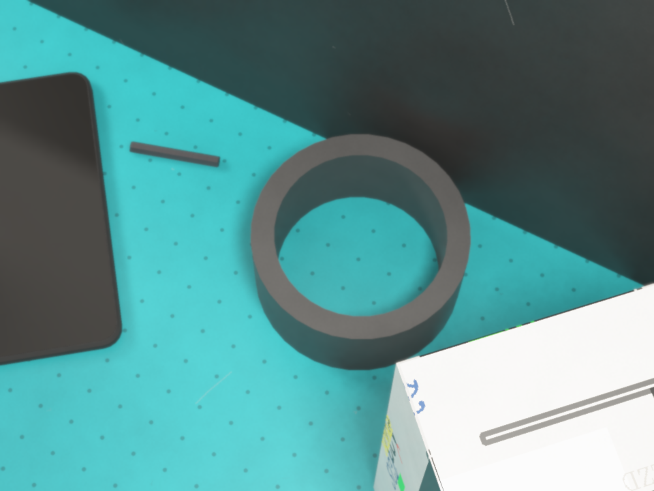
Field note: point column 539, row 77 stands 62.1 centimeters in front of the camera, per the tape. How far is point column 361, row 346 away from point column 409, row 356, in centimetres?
5
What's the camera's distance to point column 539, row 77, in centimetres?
62.1
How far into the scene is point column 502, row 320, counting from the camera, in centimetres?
75.2
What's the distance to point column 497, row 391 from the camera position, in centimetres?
50.3
